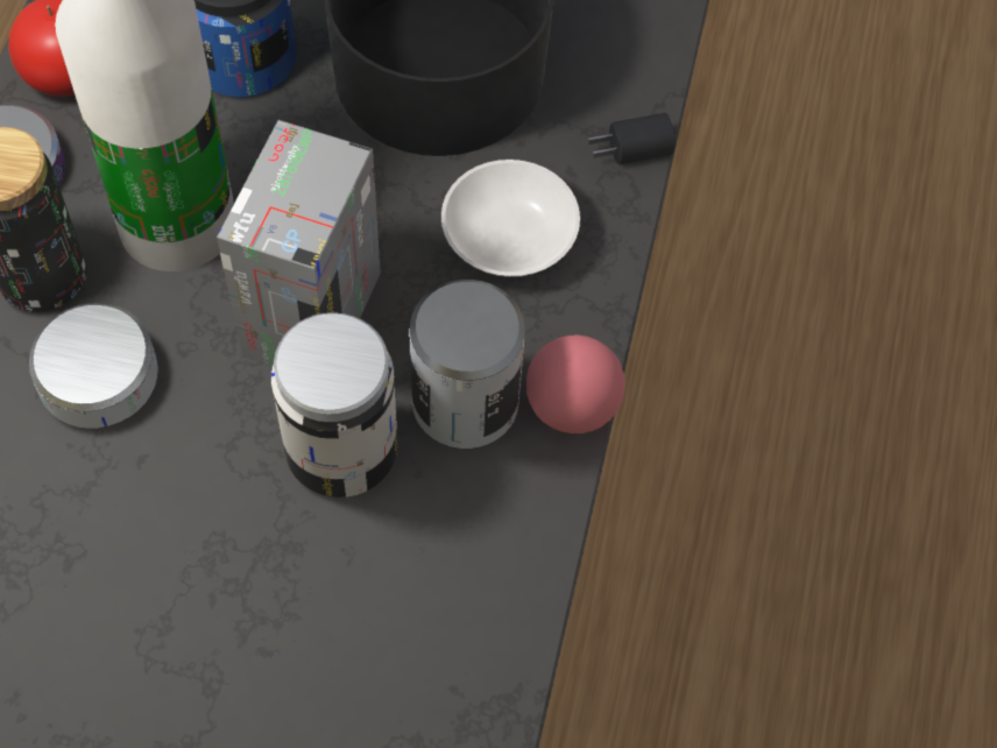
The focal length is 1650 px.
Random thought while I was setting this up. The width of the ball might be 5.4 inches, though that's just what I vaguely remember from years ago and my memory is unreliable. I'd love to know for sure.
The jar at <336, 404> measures 2.9 inches across.
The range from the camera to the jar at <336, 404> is 39.7 inches.
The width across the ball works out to 2.6 inches.
